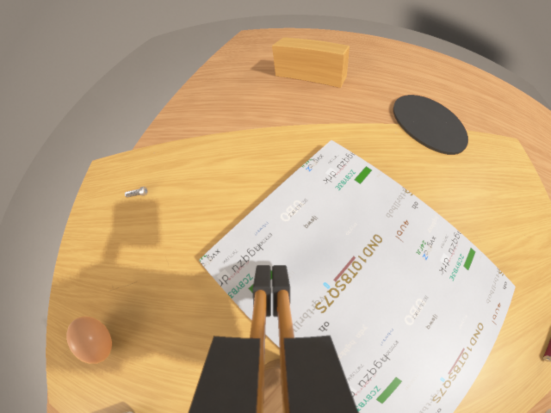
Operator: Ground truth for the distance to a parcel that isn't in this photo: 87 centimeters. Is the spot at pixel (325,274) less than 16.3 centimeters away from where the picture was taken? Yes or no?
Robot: yes
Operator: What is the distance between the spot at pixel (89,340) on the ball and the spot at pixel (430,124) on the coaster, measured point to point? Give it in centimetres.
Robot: 37.5 centimeters
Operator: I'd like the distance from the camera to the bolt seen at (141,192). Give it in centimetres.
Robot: 18.8 centimeters
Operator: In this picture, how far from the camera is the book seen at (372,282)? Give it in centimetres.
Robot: 12.6 centimeters
